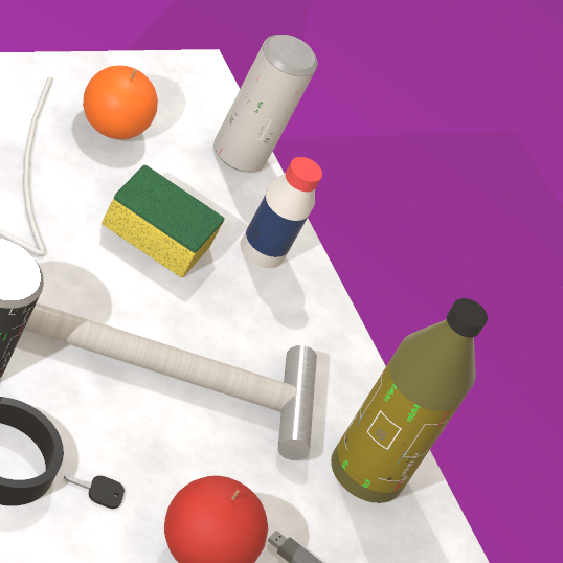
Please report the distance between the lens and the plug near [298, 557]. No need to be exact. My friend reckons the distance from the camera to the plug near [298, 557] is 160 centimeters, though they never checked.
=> The camera is 204 centimeters from the plug near [298, 557].
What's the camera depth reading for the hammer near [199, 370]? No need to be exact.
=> Depth: 212 centimeters.
